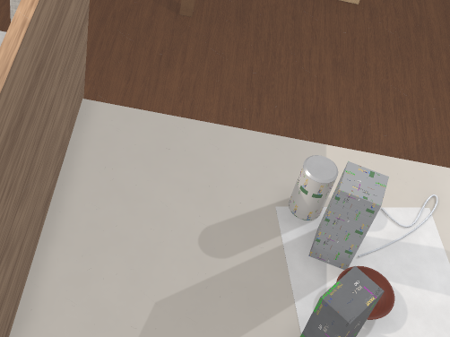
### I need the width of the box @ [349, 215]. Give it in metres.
roughly 0.08 meters

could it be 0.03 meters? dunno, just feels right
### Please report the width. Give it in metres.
roughly 0.08 meters

